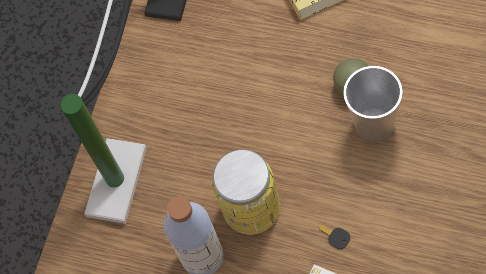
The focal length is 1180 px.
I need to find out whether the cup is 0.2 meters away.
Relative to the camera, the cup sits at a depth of 1.67 meters.
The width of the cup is 0.08 meters.
